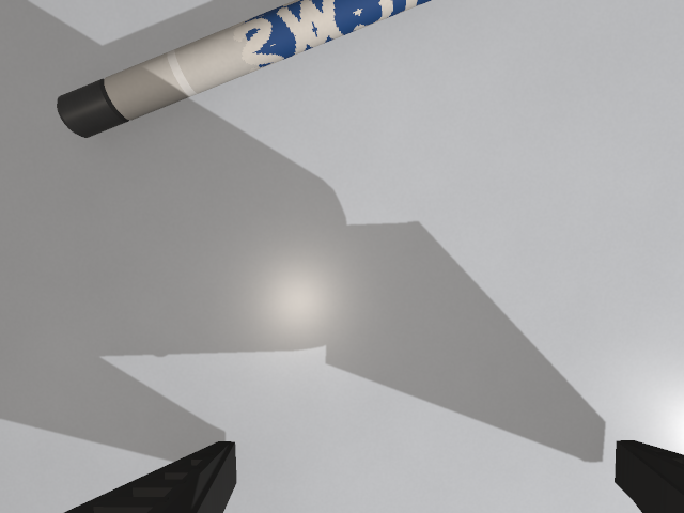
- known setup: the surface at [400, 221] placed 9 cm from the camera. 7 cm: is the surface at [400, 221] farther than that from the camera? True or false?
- True
